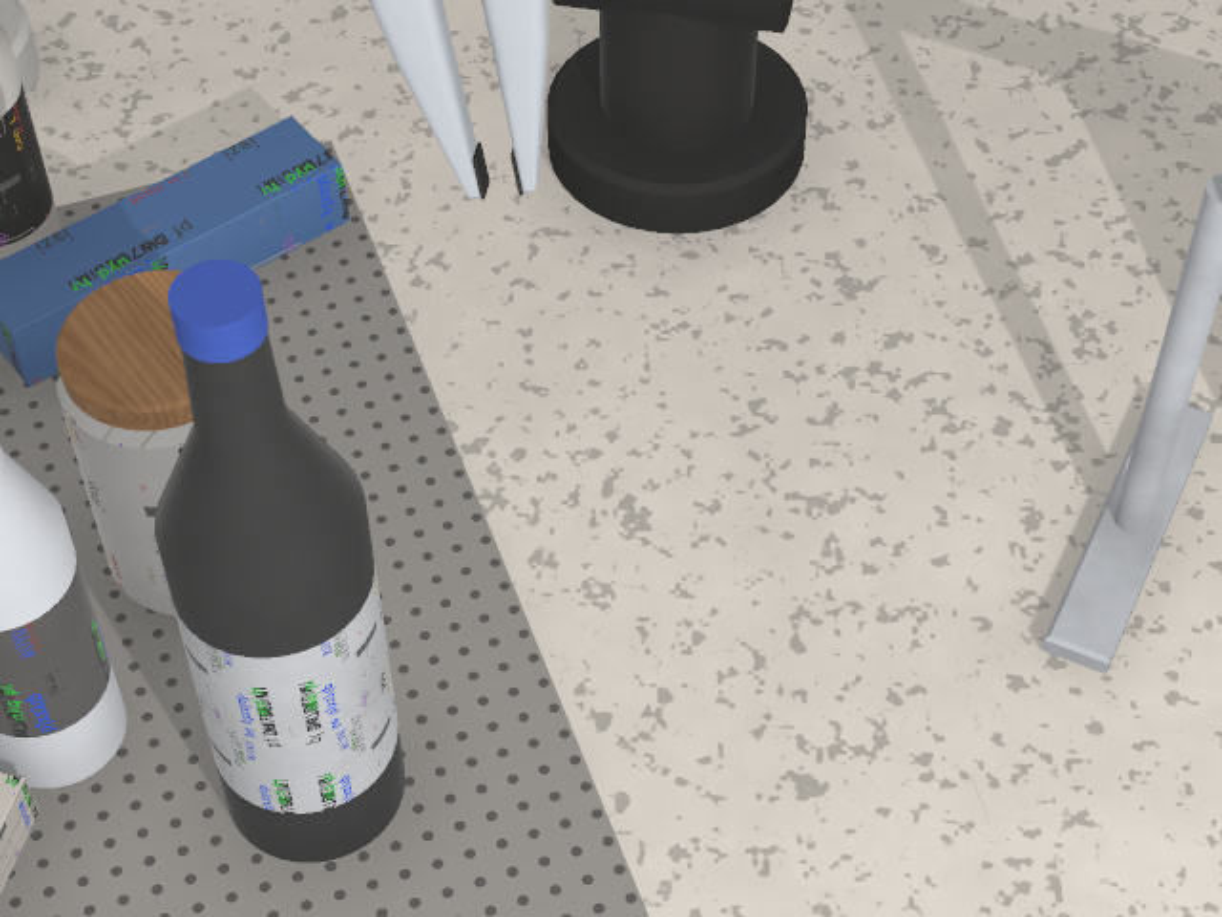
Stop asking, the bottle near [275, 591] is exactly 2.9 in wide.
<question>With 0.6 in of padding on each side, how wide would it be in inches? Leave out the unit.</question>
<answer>4.1</answer>
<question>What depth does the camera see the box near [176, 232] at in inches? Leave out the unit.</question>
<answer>43.5</answer>
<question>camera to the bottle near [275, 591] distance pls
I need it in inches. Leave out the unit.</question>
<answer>30.7</answer>
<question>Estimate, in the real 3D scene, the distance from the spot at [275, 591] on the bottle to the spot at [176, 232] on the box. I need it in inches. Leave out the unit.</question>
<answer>14.8</answer>
